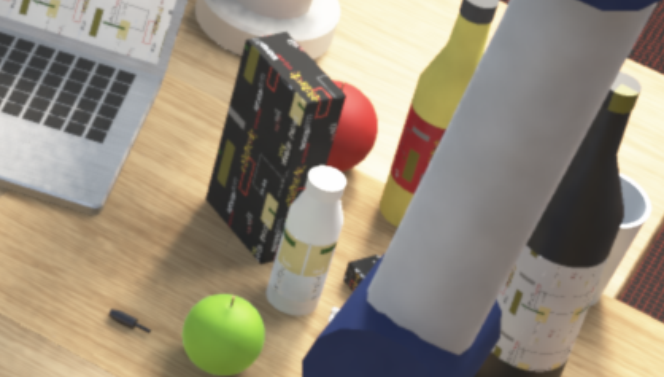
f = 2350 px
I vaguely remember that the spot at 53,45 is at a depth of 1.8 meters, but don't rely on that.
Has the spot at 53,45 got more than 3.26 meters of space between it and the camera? no
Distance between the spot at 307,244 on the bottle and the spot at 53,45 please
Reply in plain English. About 0.38 meters, straight-line.
